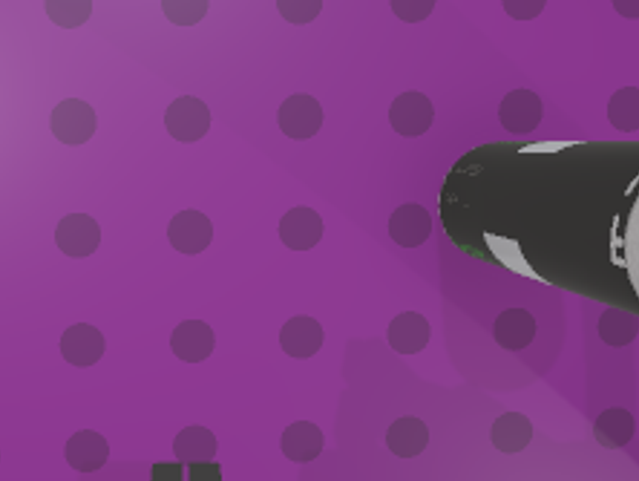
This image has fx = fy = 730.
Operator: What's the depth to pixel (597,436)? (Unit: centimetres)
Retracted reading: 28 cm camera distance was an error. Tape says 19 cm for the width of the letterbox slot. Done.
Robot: 37.4
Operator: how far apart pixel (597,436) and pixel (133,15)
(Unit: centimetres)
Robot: 28.7
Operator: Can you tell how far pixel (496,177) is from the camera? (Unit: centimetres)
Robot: 29.2
